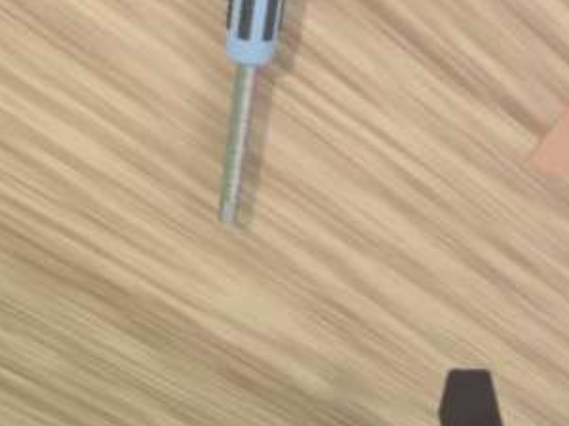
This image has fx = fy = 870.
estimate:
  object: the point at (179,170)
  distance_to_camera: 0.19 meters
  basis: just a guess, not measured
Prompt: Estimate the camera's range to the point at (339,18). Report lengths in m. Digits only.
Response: 0.228

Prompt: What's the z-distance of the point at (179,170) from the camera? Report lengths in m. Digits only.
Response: 0.263

